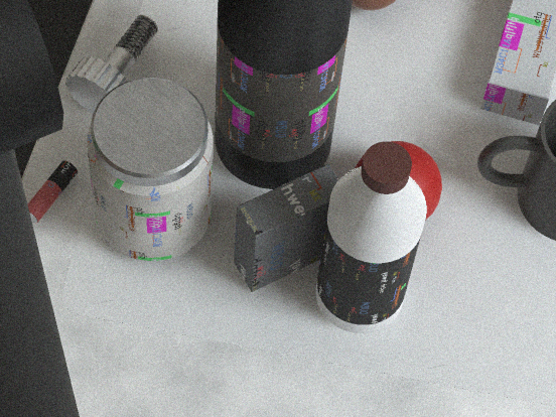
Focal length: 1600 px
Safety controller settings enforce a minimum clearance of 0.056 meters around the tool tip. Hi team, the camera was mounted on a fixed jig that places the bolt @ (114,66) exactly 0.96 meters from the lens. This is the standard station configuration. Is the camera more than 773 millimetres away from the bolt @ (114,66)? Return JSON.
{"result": true}
